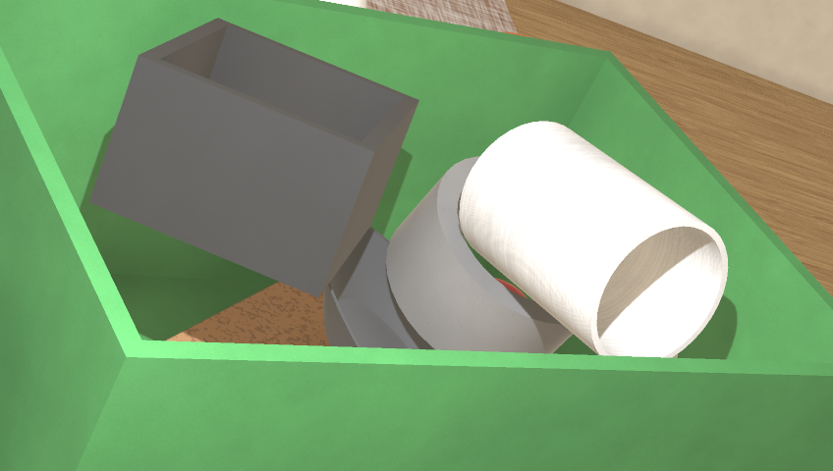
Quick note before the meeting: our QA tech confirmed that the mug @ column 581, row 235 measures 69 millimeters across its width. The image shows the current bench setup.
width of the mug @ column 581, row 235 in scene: 69 millimeters
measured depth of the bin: 651 millimeters
